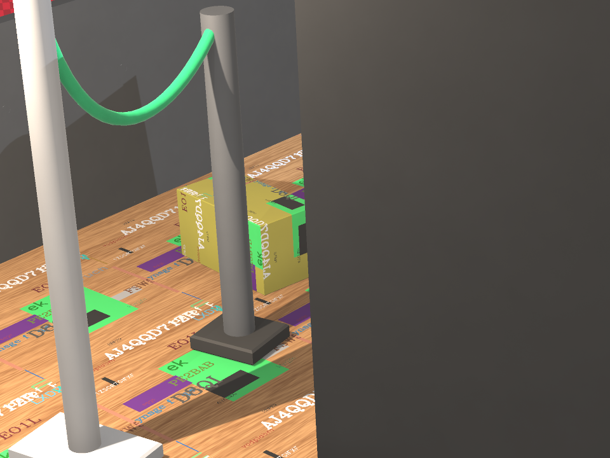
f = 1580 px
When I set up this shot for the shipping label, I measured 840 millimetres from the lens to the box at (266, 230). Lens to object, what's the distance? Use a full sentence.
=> The z-distance from the camera to the box at (266, 230) is 840 millimetres.
